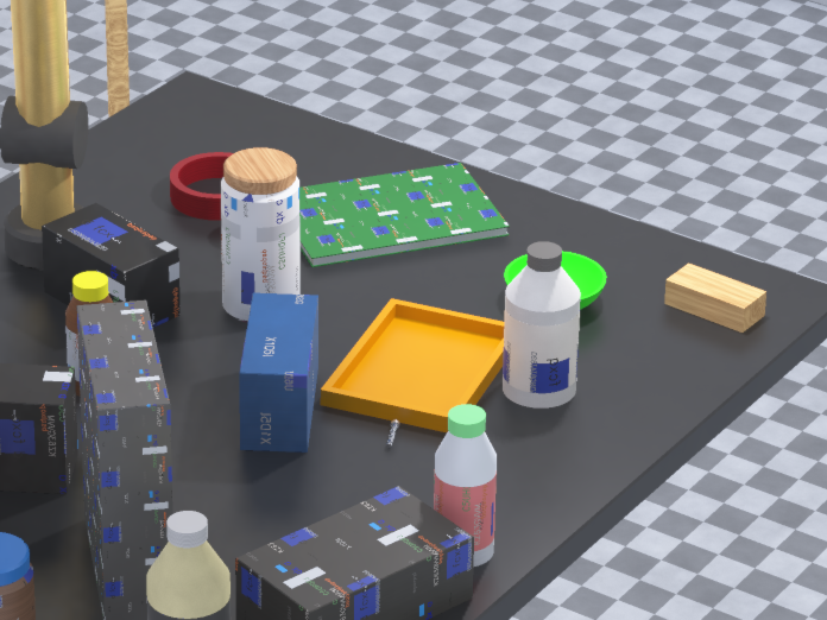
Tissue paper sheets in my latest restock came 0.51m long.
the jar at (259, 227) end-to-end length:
0.13m
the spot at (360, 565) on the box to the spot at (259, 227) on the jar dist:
0.47m
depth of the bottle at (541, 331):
3.02m
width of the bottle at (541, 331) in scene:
0.06m
